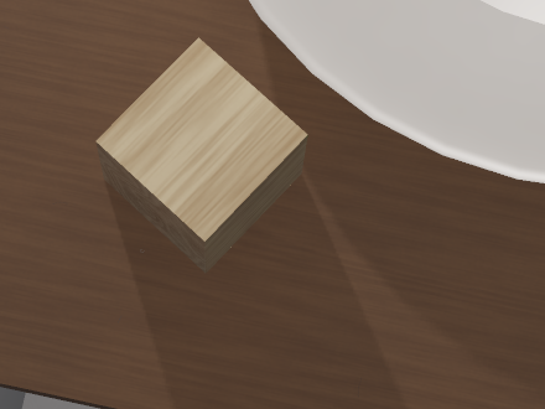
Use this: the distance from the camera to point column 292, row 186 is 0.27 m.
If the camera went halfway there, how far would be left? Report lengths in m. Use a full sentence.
It works out to 0.135 m.
